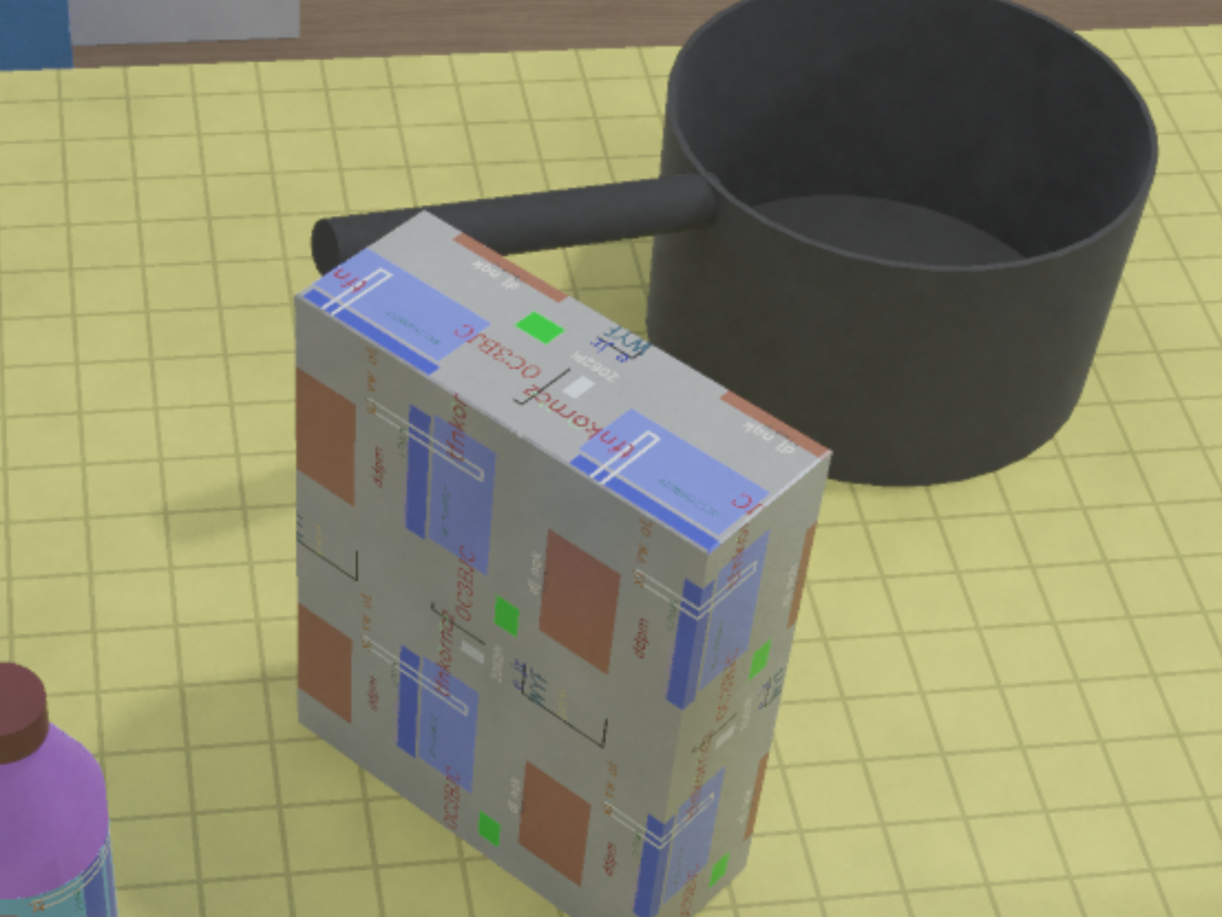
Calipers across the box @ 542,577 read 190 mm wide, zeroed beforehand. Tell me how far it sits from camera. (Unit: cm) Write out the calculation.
True size = 19.0 cm (as stated)
Endpoints: (297, 448), (772, 730)
Size in pixels = √((772 − 297)² + (730 − 448)²) = 552 px
Focal length ≈ 2550 px
Depth = focal length × true size ÷ size in pixels = 2550 × 19.0 ÷ 552 = 87.8 cm
